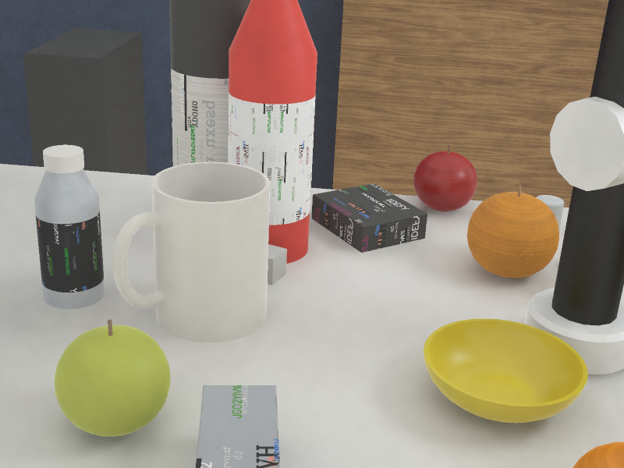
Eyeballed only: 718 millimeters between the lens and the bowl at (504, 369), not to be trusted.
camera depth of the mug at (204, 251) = 614 millimeters
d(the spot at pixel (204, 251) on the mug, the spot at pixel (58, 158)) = 135 millimeters
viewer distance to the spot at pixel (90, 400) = 502 millimeters
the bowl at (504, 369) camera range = 621 millimeters
